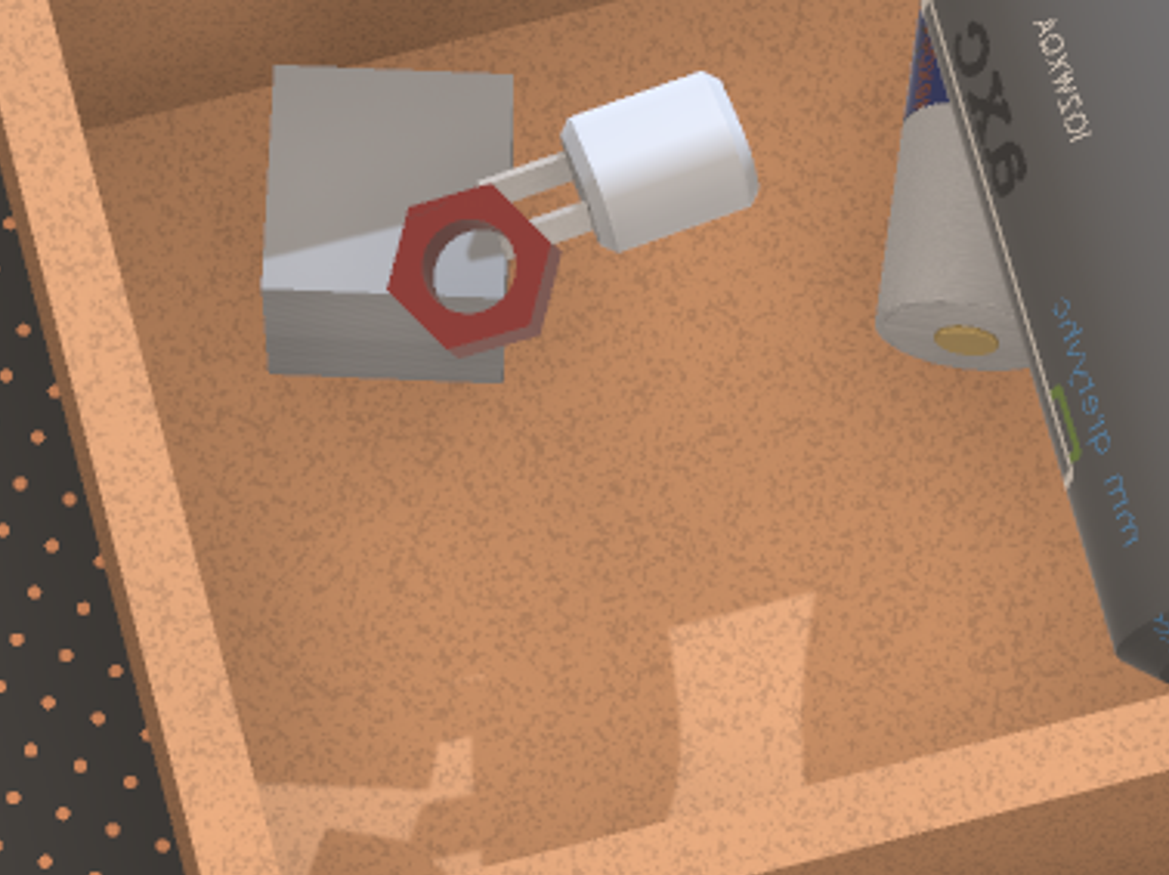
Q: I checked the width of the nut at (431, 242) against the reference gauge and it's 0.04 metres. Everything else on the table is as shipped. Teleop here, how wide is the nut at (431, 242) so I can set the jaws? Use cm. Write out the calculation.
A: Real size ~ 4.0 cm (given)
Answer: 4.0 cm
